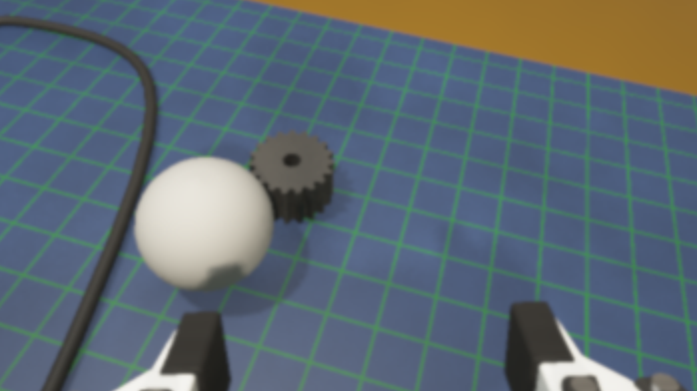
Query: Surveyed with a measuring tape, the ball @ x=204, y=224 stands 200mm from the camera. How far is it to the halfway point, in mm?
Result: 100
